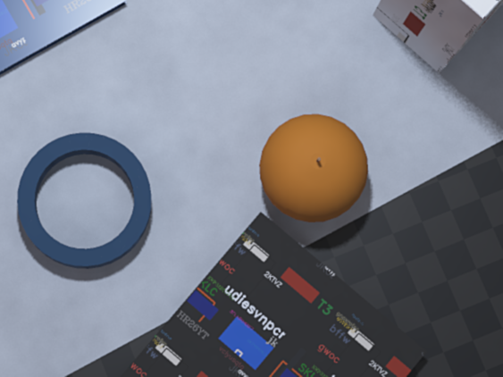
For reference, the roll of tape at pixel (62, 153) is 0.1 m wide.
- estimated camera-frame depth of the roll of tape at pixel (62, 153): 1.34 m
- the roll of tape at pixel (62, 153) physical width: 0.1 m
